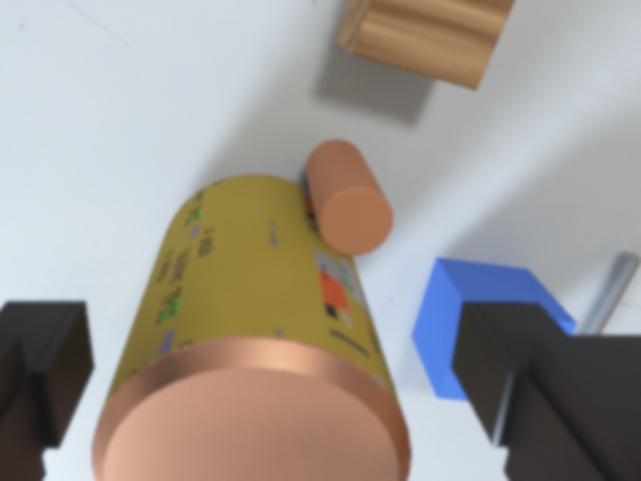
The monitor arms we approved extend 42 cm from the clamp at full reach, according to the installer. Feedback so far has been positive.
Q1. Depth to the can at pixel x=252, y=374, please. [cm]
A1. about 11 cm

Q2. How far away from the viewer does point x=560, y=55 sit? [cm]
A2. about 20 cm

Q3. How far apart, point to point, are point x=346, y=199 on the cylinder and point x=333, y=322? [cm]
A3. about 4.4 cm

